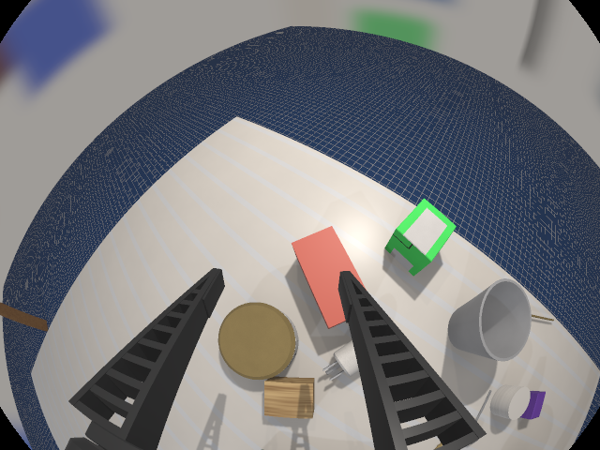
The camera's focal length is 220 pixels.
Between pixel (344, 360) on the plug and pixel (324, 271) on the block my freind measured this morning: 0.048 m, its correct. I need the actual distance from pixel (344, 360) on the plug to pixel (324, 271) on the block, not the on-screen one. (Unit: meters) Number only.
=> 0.048
